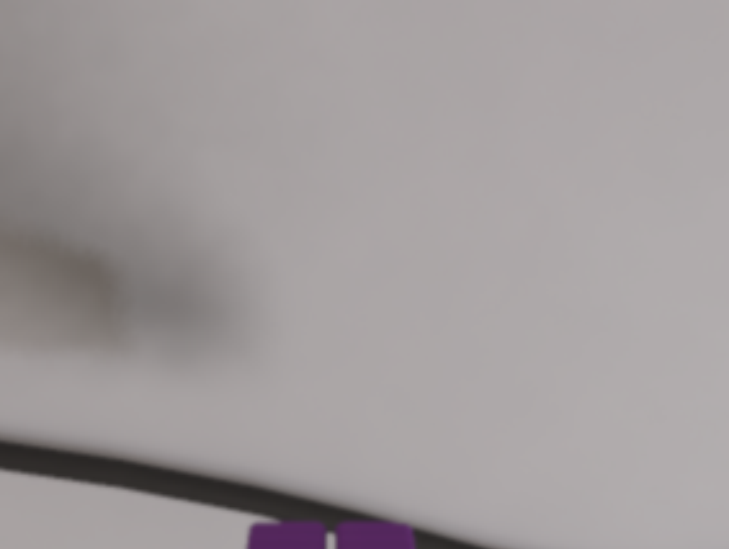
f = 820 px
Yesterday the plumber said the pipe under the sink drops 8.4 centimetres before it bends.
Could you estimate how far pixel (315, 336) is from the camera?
about 15.9 centimetres
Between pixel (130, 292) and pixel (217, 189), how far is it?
about 2.6 centimetres
